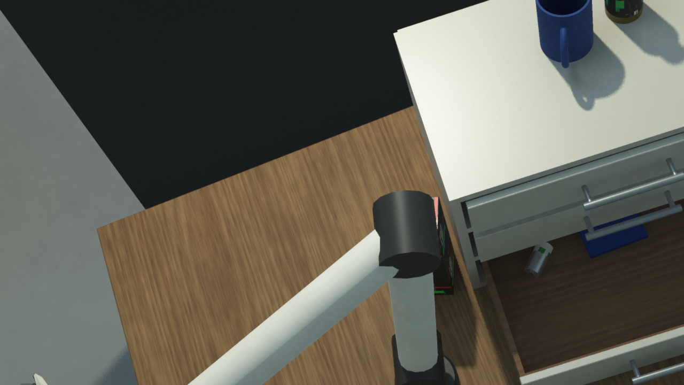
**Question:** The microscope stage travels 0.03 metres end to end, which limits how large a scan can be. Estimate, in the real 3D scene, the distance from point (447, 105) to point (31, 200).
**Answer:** 1.79 metres

